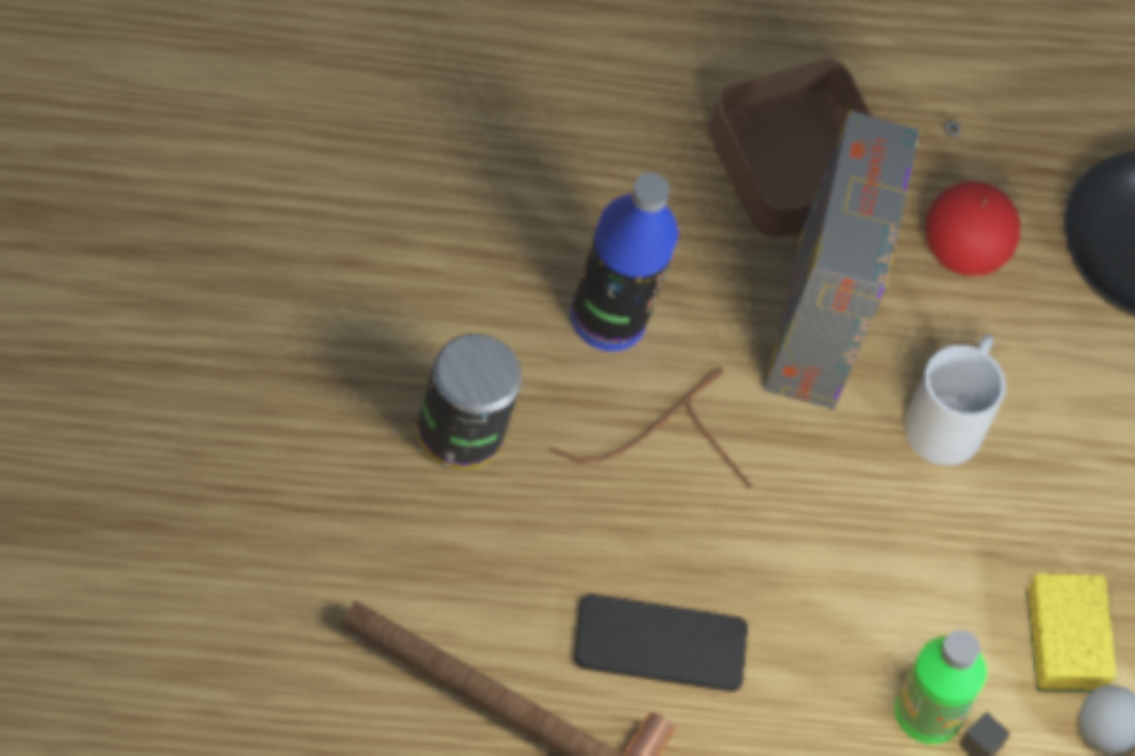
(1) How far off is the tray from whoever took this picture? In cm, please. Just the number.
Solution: 450
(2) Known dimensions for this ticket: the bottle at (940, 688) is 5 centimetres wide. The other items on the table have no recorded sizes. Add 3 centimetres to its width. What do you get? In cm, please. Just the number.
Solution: 8
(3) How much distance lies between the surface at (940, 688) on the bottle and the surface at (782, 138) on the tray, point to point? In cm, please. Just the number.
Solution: 55
